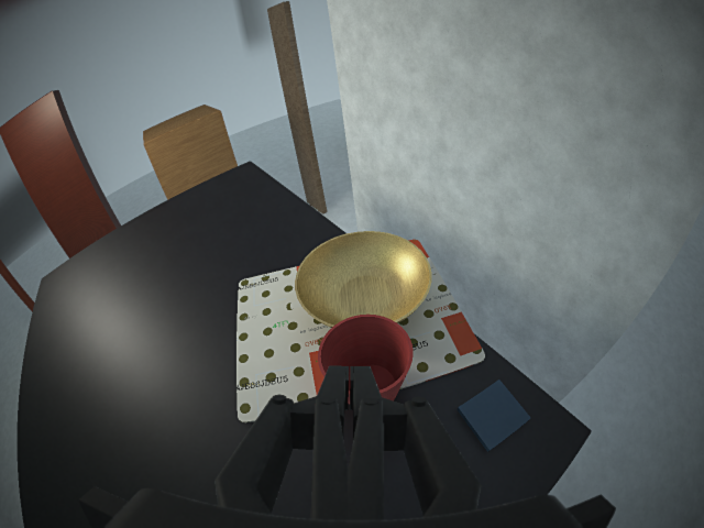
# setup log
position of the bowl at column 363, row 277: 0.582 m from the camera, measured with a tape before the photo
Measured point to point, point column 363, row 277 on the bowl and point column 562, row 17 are 0.699 m apart.
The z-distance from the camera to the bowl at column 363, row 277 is 0.582 m.
